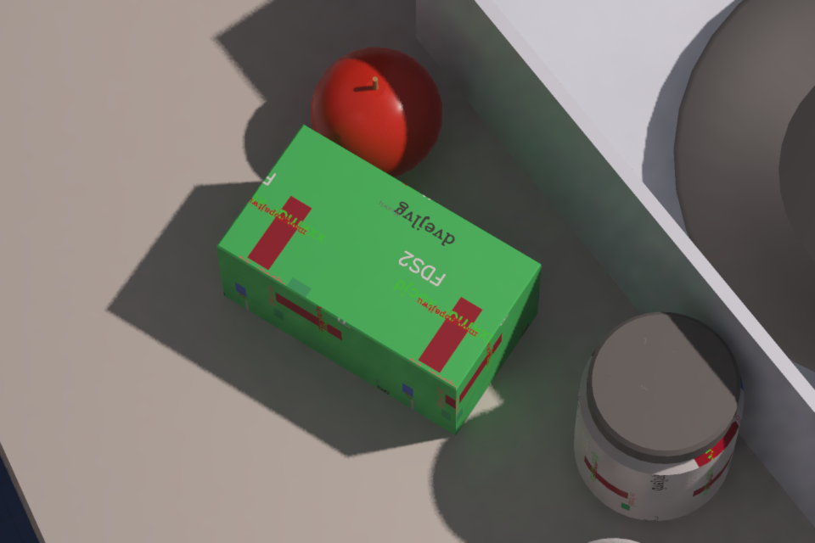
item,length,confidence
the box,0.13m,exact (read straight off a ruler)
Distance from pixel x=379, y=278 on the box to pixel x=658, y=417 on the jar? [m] 0.14m
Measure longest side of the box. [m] 0.13m
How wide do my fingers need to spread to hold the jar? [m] 0.07m
